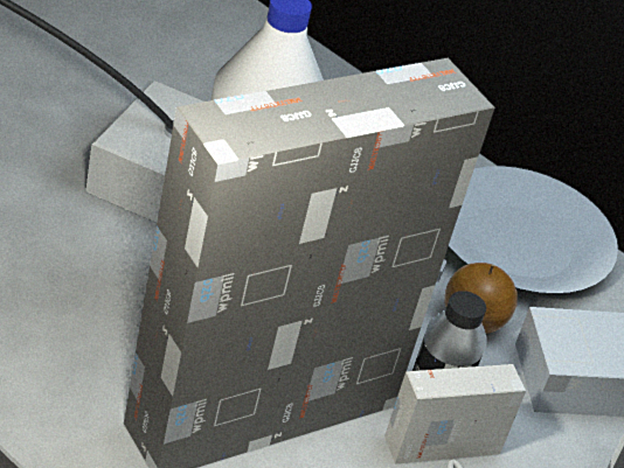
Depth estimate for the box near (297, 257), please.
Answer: Maybe 42 in.
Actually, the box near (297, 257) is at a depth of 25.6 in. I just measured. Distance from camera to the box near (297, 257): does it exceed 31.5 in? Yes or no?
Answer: No
